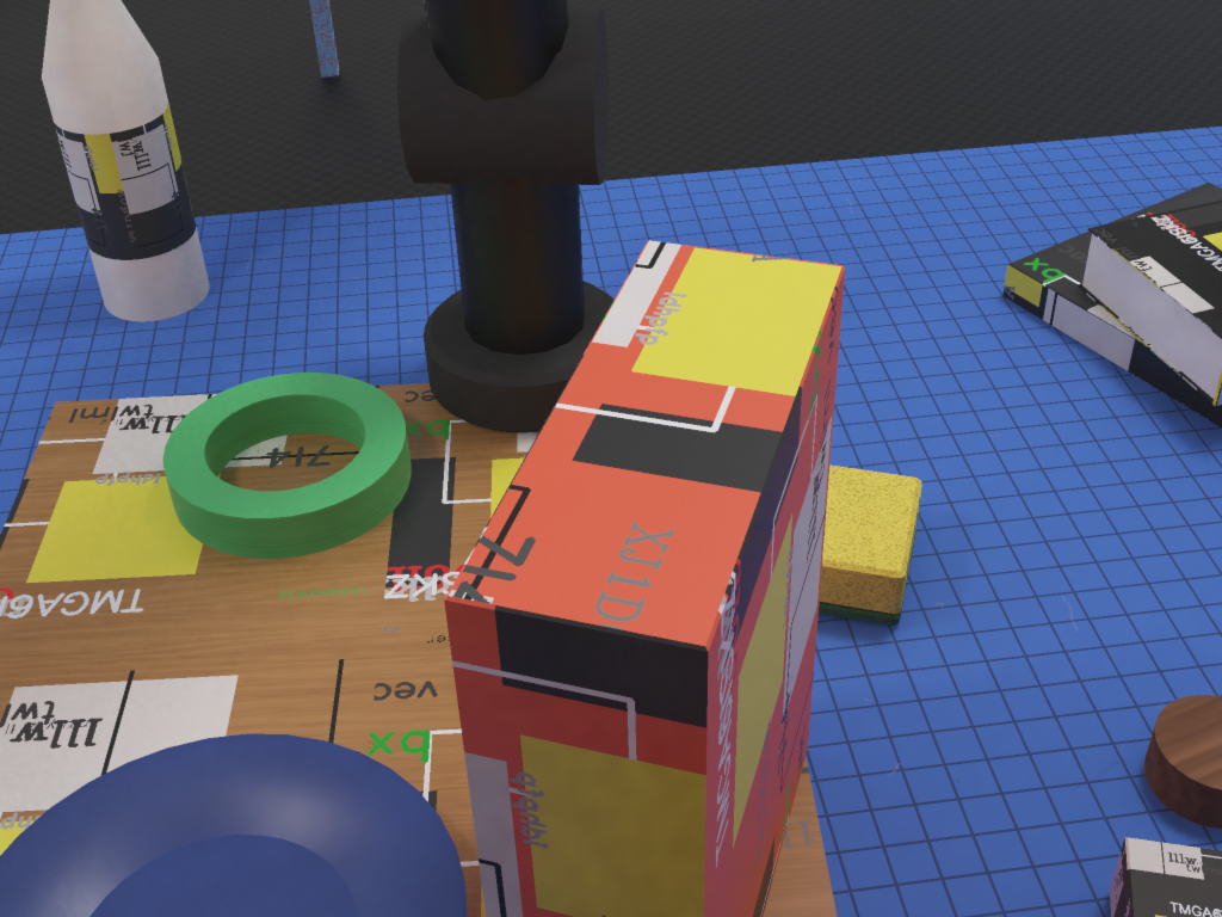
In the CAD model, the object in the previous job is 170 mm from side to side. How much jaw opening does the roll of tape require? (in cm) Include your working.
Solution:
Depth ≈ 69.9 cm
Edges: (170, 491), (407, 439)
Apparent size = √((407 - 170)² + (491 - 439)²) = 243 px
Focal length ≈ 1500 px
True size = depth · apparent size / focal length = 69.9 · 243 / 1500 = 11.3 cm
